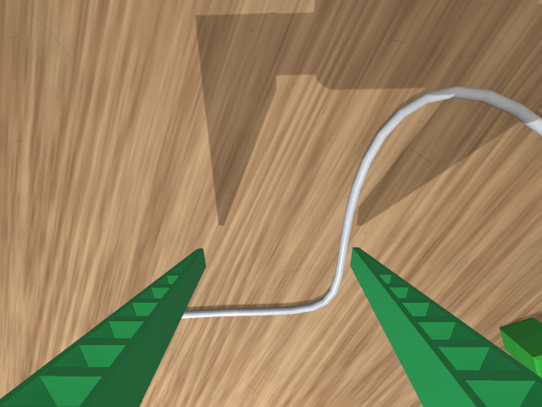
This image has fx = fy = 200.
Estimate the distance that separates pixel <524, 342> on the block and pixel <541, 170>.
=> 139 millimeters
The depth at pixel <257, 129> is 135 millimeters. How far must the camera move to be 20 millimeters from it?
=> 115 millimeters
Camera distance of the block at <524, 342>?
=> 162 millimeters
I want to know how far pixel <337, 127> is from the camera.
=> 133 millimeters
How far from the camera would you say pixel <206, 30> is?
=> 119 millimeters
